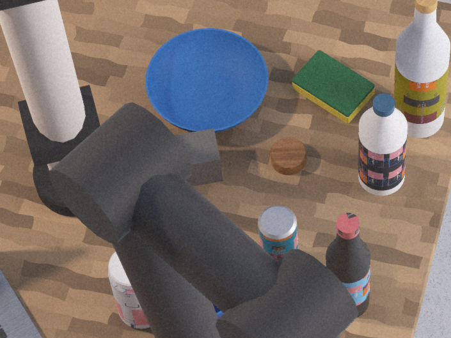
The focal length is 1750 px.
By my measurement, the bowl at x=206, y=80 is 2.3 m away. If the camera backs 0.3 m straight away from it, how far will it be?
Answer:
2.6 m
